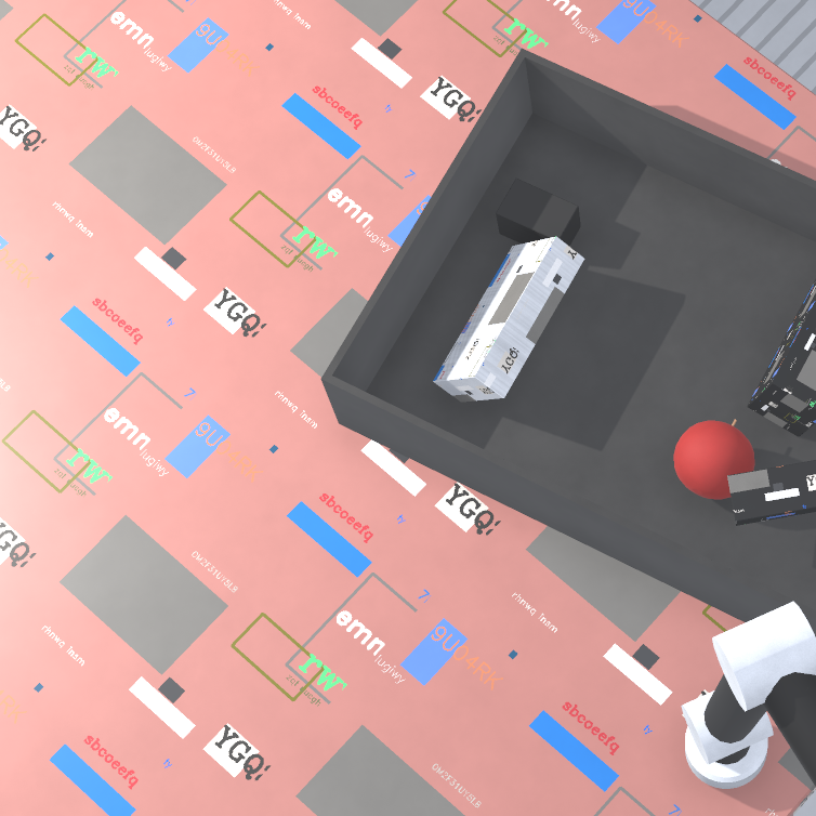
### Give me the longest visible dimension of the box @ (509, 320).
It's 0.6 ft long.

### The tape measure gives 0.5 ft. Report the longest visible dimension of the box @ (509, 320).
It's 0.5 ft long.

